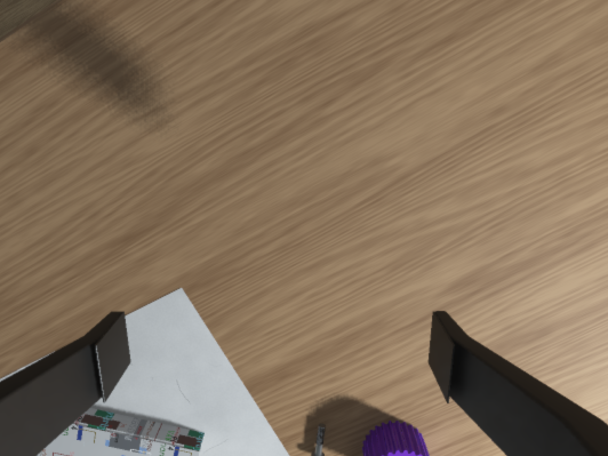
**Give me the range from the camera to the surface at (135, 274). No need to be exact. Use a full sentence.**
The range from the camera to the surface at (135, 274) is 0.23 metres.

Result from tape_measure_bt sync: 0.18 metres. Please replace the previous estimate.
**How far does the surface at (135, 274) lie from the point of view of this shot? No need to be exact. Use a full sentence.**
The surface at (135, 274) has a depth from the camera of 0.18 metres.

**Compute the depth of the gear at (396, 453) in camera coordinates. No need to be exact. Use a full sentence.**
The range from the camera to the gear at (396, 453) is 0.18 metres.

